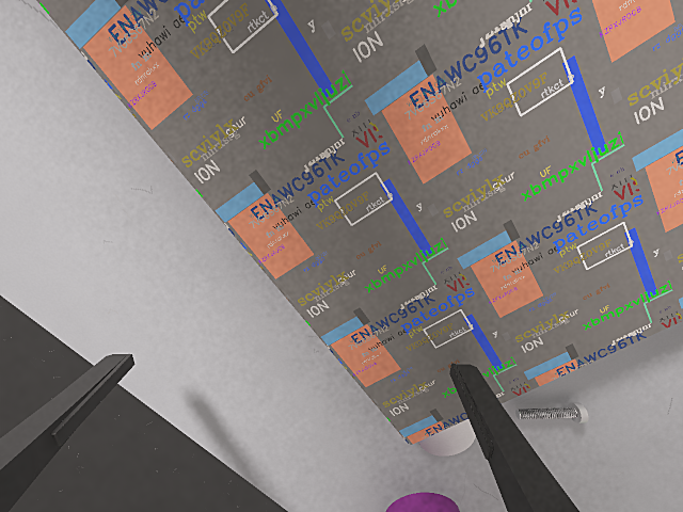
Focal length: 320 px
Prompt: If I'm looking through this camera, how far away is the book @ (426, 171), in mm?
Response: 87 mm

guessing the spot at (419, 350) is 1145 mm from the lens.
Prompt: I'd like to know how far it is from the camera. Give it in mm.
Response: 108 mm

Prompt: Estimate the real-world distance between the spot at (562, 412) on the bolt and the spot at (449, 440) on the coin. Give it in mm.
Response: 47 mm

